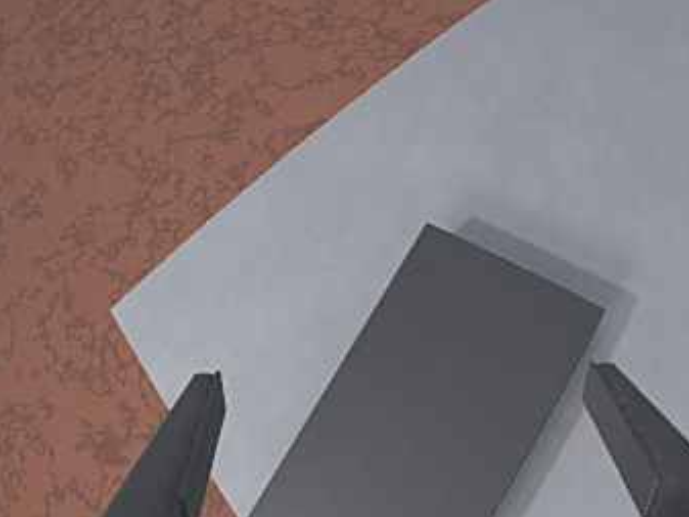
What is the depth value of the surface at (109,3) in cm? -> About 218.4 centimetres.
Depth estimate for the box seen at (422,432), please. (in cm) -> It's about 37.8 centimetres away.
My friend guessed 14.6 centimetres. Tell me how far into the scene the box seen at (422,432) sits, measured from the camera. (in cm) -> Somewhere near 37.8 centimetres.
